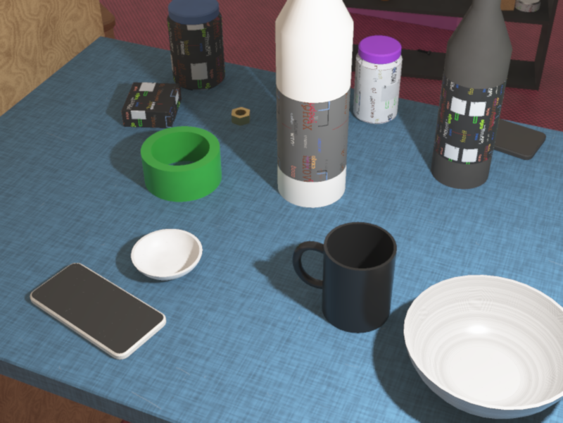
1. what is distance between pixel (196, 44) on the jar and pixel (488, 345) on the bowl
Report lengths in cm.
Approximately 62 centimeters.
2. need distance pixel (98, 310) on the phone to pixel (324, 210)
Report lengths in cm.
Approximately 31 centimeters.
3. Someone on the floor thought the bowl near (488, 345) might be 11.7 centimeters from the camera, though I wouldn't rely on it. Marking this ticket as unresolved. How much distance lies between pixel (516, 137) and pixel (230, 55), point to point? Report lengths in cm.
Approximately 213 centimeters.
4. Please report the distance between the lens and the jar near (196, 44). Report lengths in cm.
Approximately 120.6 centimeters.
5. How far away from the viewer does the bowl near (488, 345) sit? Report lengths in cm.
Approximately 85.7 centimeters.
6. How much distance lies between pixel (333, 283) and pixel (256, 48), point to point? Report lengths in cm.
Approximately 244.6 centimeters.
